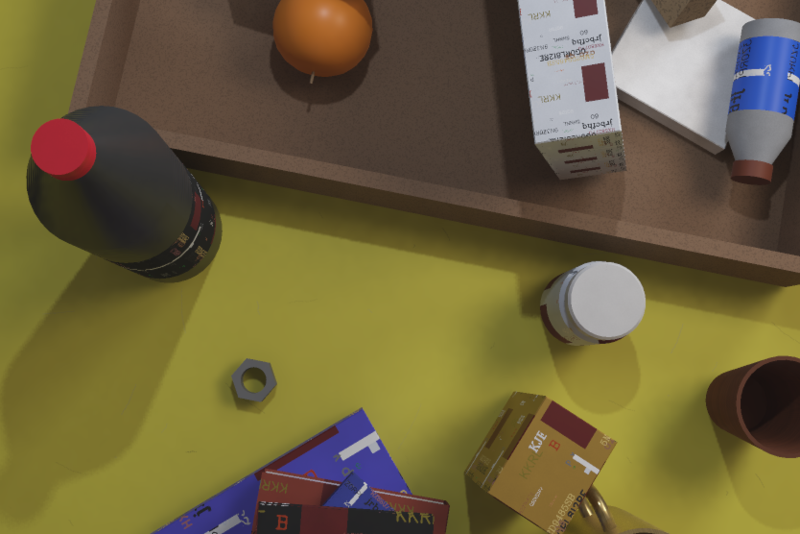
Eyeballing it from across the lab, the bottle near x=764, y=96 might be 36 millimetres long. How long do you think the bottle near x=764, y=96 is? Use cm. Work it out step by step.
Depth ≈ 74.5 cm
Edges: (750, 183), (776, 18)
Size in pixels = √((776 − 750)² + (183 − 18)²) = 167 px
Focal length ≈ 940 px
Real size = depth × size in pixels / focal length = 74.5 × 167 / 940 = 13.2 cm
